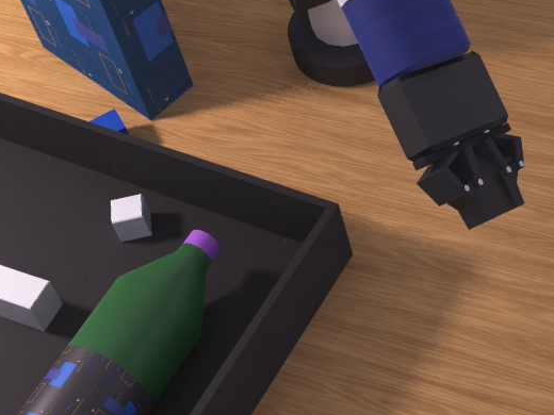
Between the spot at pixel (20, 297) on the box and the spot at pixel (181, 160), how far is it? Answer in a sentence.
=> My estimate is 19.1 cm.
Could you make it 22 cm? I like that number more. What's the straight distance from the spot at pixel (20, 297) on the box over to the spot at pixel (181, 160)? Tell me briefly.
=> Roughly 19.1 cm in a straight line.
